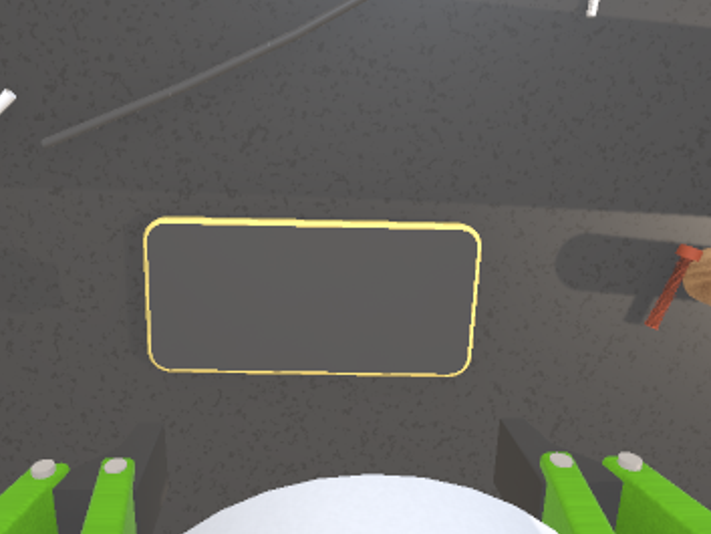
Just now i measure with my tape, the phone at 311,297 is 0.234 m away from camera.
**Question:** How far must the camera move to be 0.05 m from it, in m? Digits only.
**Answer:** 0.184

